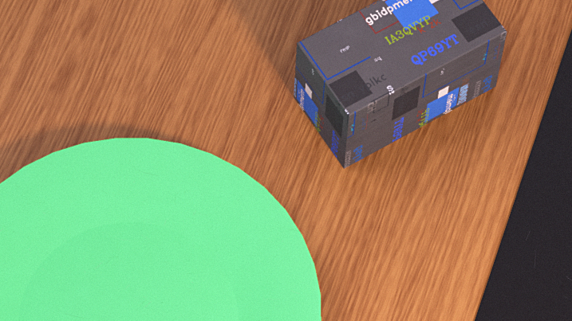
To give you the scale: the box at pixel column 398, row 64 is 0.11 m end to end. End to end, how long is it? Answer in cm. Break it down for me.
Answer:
Actual size = 11.0 cm (from the question)
Answer: 11.0 cm
